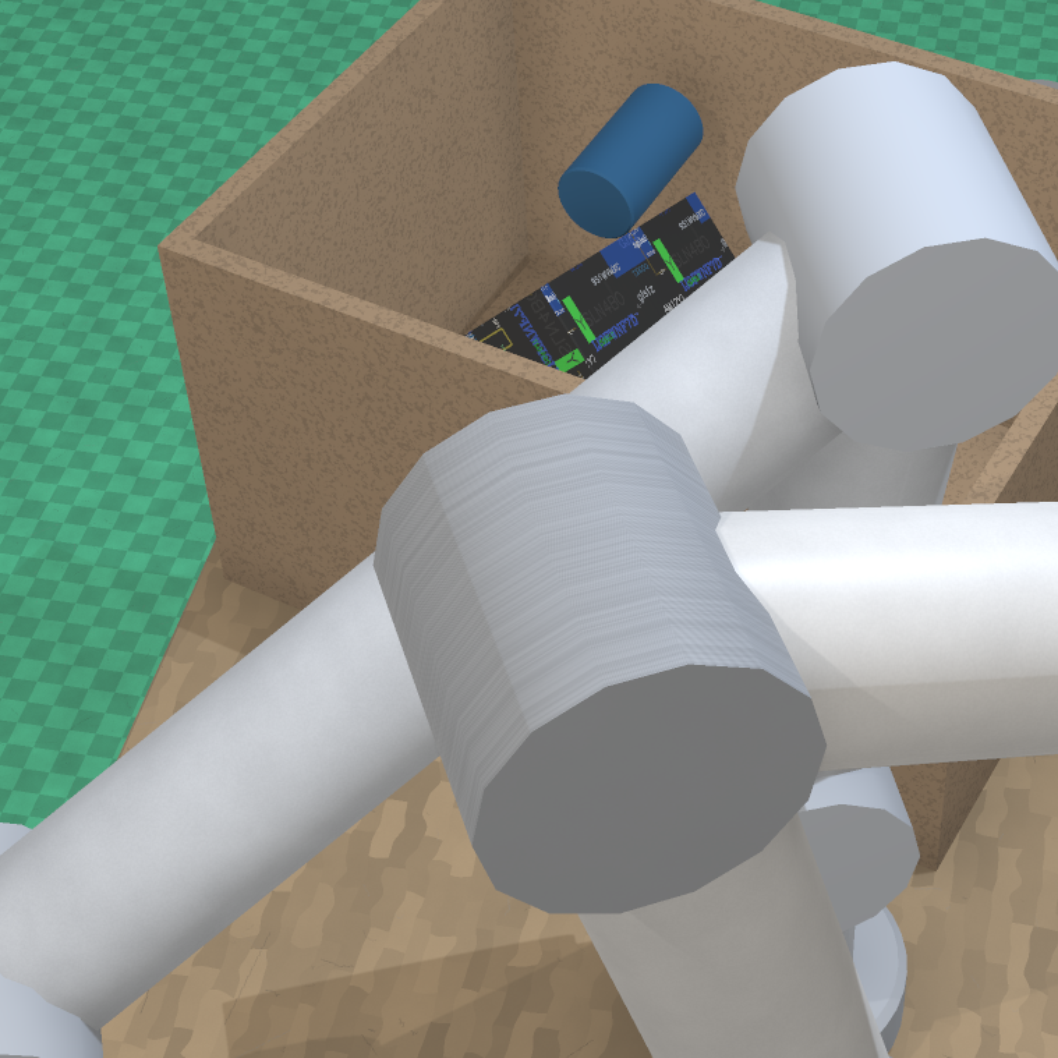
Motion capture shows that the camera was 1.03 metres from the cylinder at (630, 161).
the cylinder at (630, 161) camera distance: 1.03 metres
